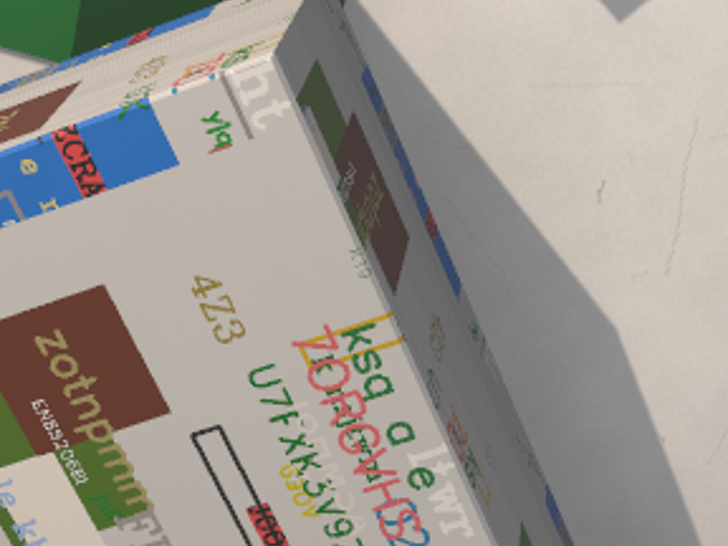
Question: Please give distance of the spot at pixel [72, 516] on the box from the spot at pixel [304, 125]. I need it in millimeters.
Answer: 88mm

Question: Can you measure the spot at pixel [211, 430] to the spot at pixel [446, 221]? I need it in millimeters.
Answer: 72mm

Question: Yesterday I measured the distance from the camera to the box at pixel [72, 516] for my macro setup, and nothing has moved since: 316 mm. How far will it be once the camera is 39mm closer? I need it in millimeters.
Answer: 277mm

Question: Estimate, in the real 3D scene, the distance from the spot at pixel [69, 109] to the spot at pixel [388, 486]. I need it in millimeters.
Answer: 85mm

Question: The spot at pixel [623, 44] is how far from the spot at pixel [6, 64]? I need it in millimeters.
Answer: 120mm

